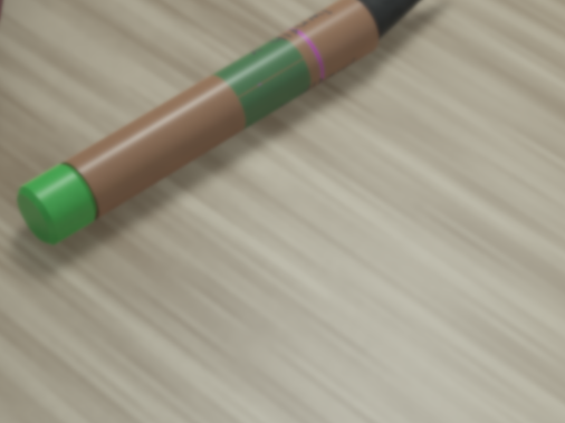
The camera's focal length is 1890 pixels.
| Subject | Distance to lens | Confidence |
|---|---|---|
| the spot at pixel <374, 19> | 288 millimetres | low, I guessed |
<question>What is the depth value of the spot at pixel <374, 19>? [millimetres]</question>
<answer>about 365 millimetres</answer>
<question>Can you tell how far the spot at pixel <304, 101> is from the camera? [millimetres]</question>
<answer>about 364 millimetres</answer>
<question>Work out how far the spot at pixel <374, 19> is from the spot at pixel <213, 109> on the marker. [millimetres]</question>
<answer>about 40 millimetres</answer>
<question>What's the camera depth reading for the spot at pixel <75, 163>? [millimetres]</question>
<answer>about 337 millimetres</answer>
